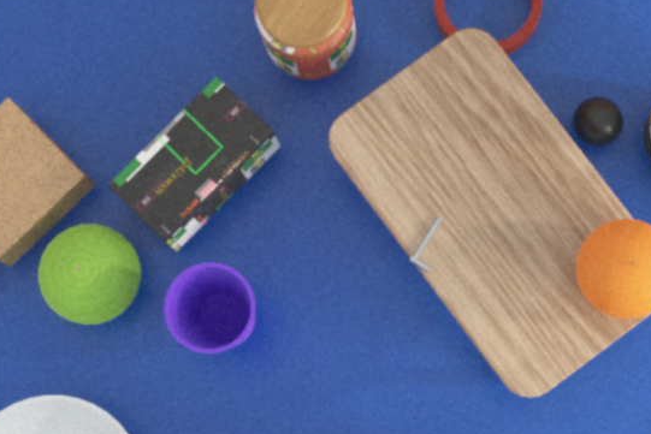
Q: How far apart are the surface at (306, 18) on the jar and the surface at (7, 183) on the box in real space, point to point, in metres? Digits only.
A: 0.29
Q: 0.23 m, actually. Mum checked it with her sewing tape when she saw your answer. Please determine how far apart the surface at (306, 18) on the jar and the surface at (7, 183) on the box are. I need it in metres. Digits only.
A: 0.23
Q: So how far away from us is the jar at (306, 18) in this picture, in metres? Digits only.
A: 1.01
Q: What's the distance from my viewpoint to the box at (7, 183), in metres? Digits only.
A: 1.06
